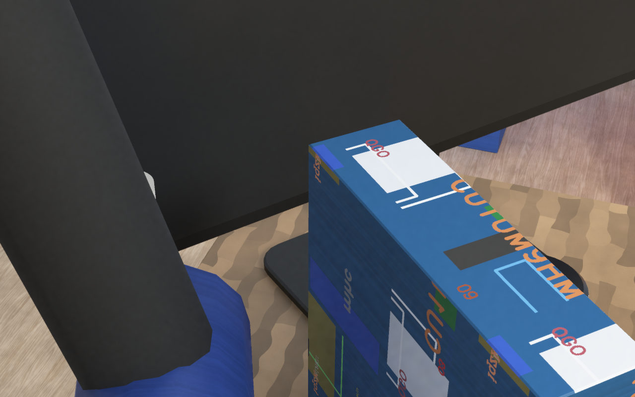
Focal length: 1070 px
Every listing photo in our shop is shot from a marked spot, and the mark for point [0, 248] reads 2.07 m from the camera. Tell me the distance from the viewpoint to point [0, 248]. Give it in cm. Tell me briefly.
You said it's 207 cm.
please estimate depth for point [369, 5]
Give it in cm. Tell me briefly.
75.9 cm from the camera.
